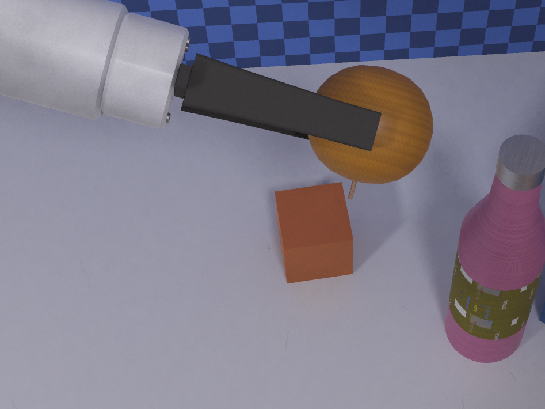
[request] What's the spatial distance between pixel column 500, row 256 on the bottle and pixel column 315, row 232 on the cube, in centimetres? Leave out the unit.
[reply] 17.6
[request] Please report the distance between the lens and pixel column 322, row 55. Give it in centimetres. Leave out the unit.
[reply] 100.5
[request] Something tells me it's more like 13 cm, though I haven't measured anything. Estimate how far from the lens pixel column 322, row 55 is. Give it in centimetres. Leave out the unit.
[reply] 100.5
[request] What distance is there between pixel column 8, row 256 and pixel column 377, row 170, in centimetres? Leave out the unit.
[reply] 44.1
